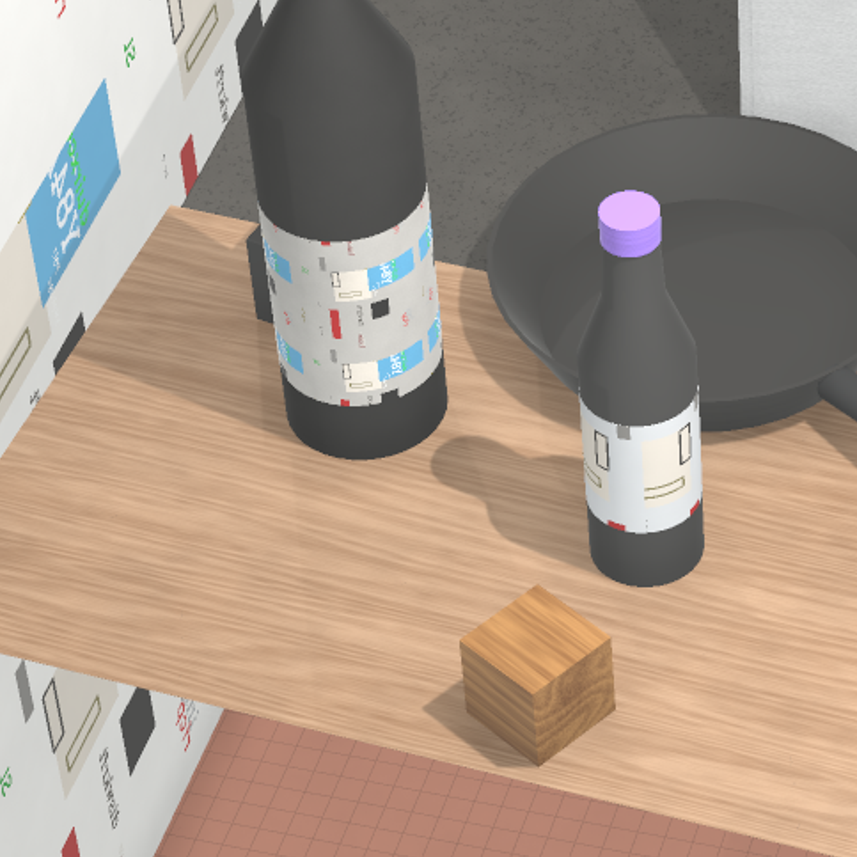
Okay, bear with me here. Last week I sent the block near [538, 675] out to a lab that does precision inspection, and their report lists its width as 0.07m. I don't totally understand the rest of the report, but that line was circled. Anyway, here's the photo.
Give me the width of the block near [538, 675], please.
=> 0.07m.
